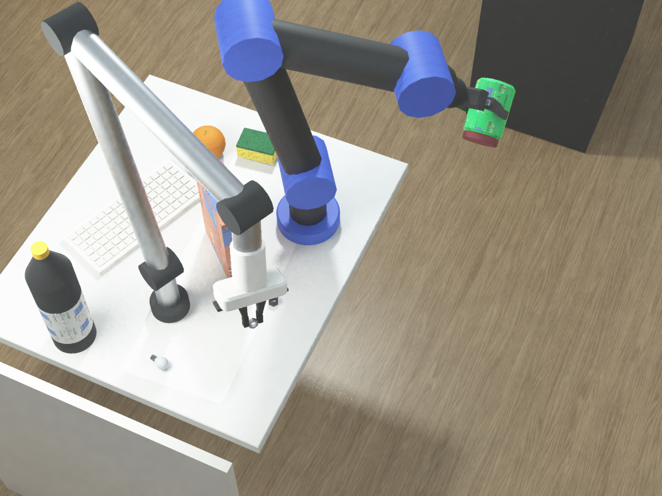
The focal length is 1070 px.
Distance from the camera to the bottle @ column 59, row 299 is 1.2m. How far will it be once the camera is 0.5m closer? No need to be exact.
0.7m.
